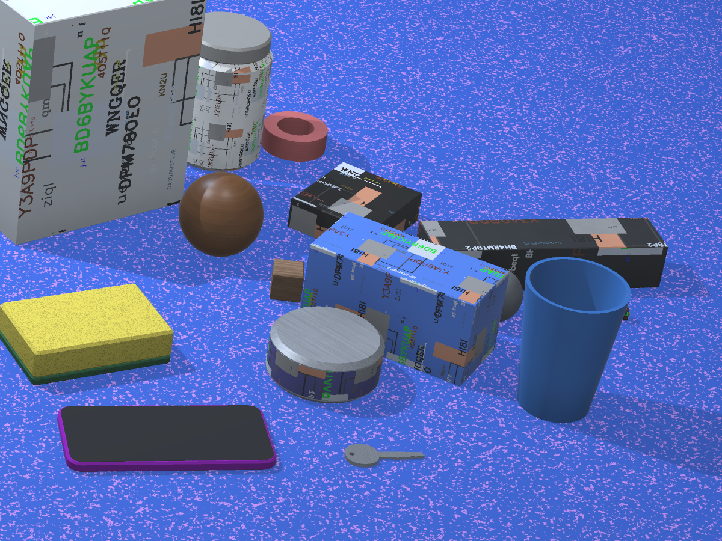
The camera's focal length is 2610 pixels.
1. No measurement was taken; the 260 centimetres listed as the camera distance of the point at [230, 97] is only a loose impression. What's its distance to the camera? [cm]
213 centimetres
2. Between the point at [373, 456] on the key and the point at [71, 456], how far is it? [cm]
22 centimetres
